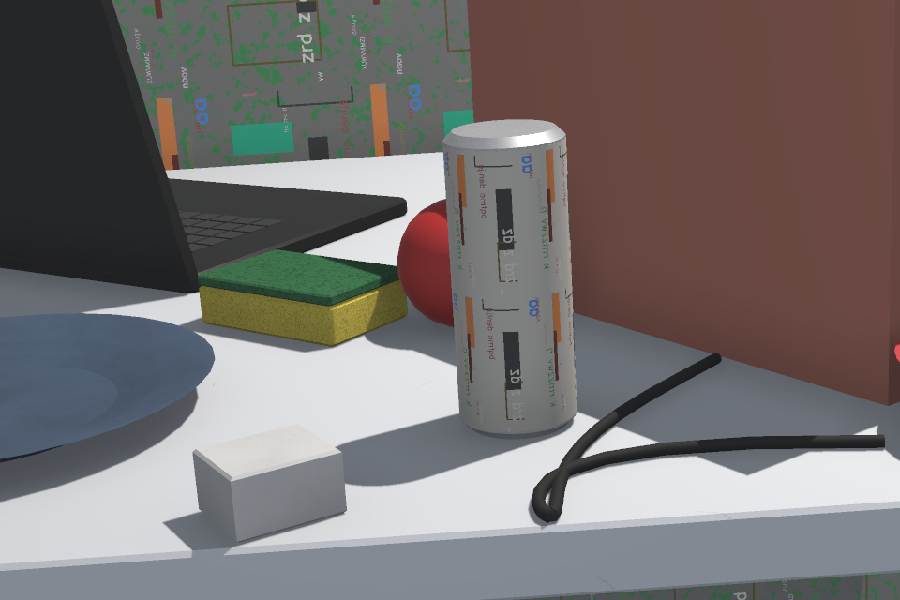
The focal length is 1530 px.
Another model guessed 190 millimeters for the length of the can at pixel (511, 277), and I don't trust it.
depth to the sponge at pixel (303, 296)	821 millimeters
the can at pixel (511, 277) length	138 millimeters
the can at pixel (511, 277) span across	52 millimeters
